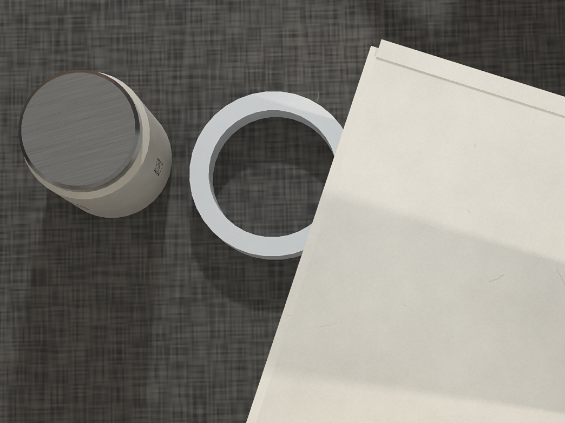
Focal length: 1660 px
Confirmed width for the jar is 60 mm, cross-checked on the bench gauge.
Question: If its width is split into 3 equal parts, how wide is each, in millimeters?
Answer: 20 mm

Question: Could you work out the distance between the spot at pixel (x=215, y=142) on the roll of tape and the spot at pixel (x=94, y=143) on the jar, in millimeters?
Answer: 94 mm

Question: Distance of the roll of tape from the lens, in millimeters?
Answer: 843 mm

